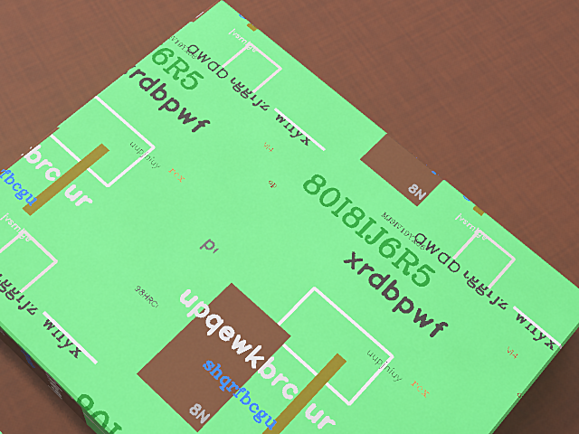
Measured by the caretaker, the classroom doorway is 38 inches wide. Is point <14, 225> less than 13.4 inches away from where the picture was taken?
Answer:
yes
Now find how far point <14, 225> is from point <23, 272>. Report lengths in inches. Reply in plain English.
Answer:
Measured in 3D, the distance from point <23, 272> to point <14, 225> is 0.6 inches.
